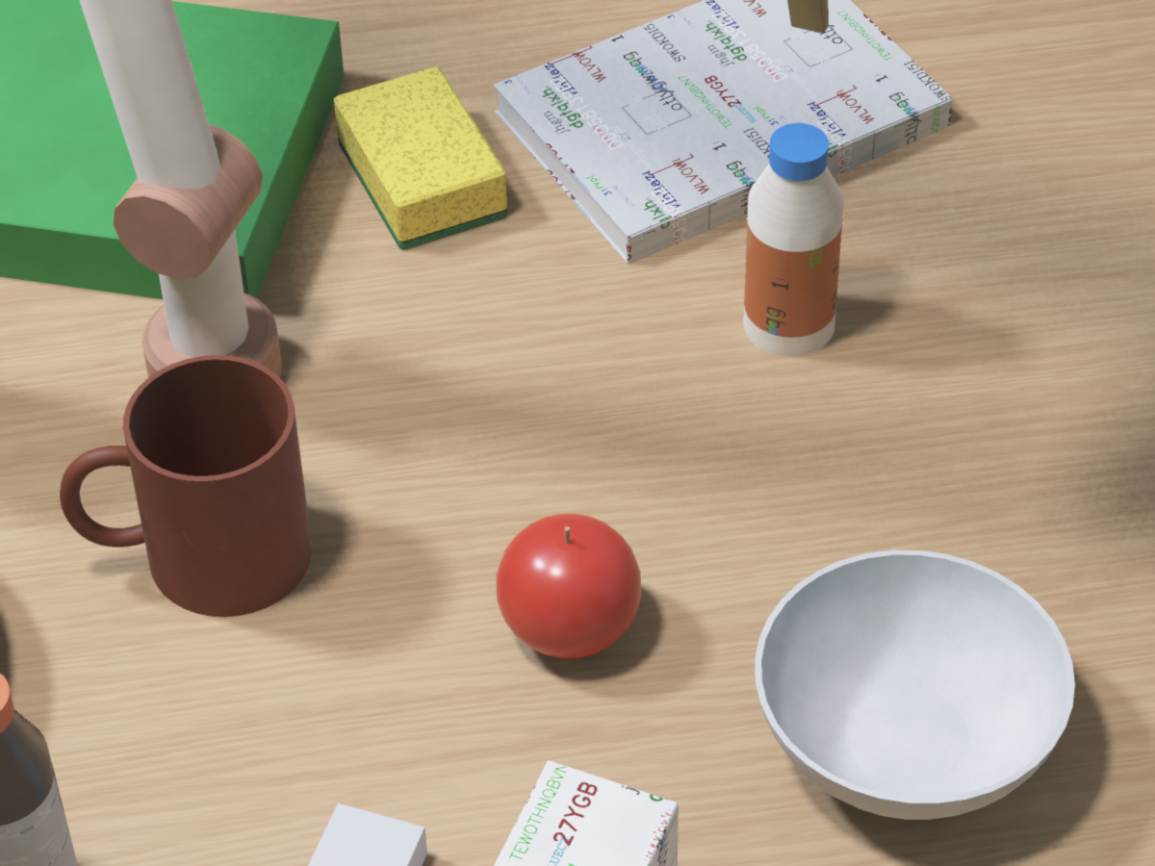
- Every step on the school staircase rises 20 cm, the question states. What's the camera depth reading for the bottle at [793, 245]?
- 150 cm
